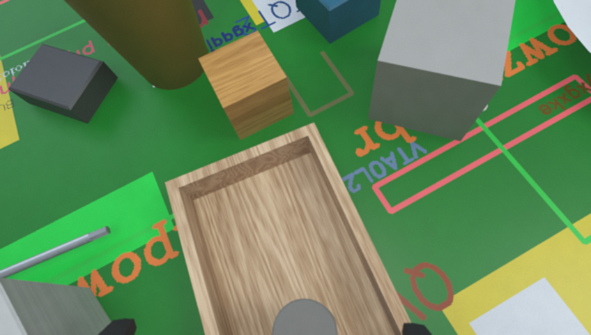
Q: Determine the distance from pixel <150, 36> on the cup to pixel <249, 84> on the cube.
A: About 5.8 centimeters
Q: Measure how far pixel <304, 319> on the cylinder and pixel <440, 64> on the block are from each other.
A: About 12.3 centimeters
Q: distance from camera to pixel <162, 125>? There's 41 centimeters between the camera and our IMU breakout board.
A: About 22.8 centimeters
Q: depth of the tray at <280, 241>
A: About 19 centimeters
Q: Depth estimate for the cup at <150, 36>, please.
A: About 18.9 centimeters
